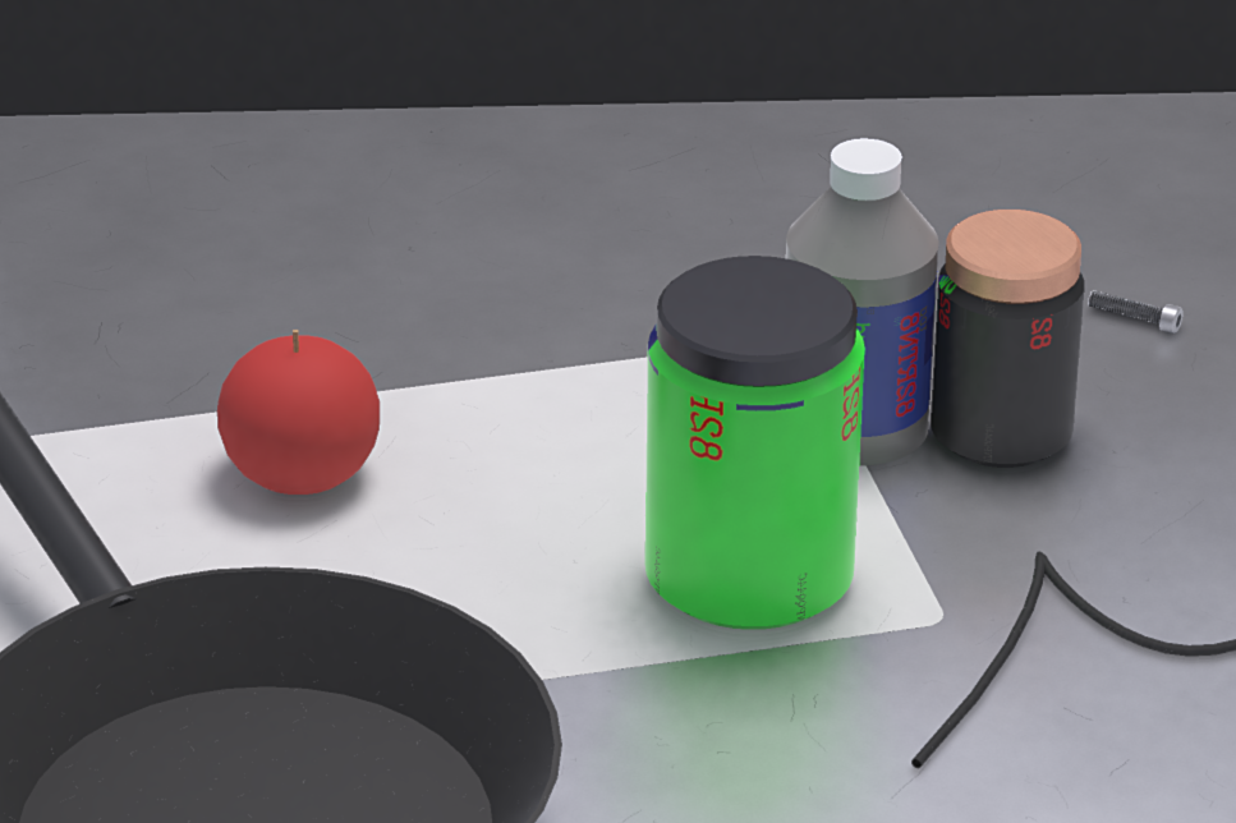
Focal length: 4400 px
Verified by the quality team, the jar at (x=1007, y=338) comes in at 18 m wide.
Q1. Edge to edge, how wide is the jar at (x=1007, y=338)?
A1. 18 m can't be right. It looks like about 0.06 m.

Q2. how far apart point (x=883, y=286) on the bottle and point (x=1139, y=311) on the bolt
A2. 0.19 m

